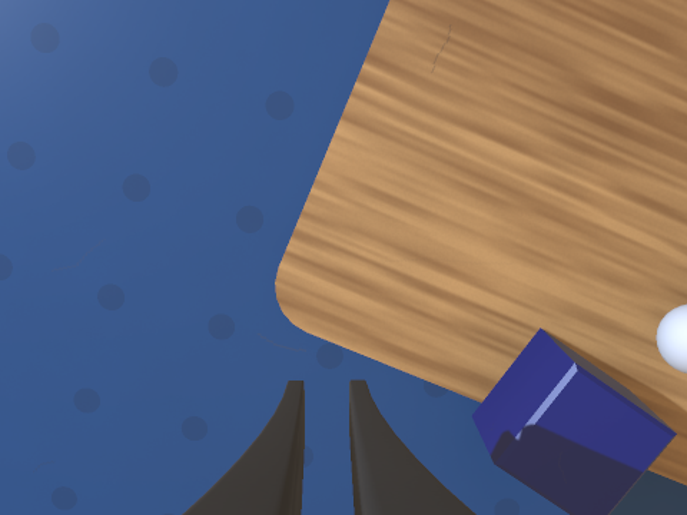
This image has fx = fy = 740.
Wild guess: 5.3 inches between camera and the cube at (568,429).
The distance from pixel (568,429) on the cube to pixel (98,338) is 6 inches.
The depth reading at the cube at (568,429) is 8.5 inches.
